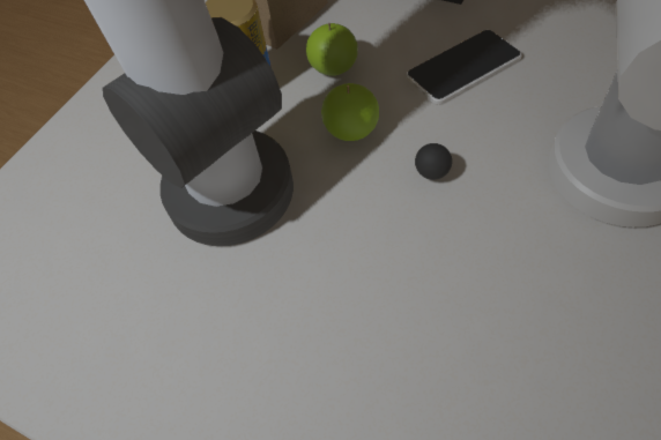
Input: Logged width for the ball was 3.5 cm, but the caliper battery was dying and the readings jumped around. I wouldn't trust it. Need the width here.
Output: 3.7 cm.
